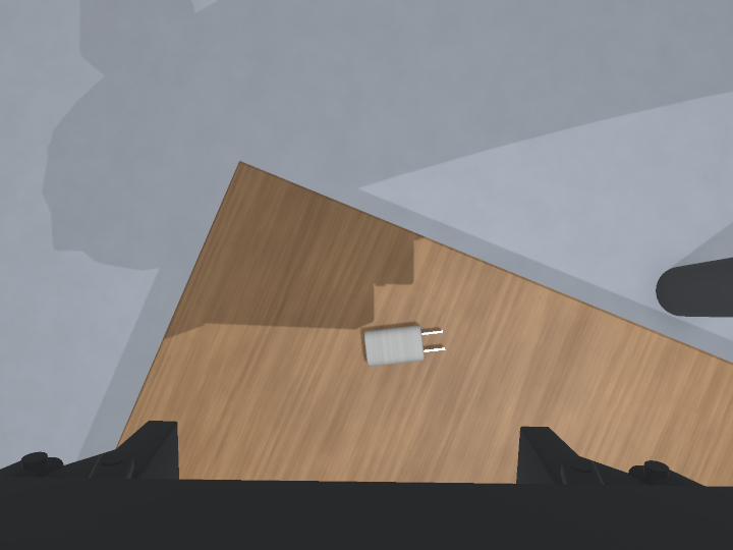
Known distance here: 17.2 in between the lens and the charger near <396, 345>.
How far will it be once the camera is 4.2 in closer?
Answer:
13 in
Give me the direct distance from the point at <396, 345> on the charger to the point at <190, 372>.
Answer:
~6.5 in
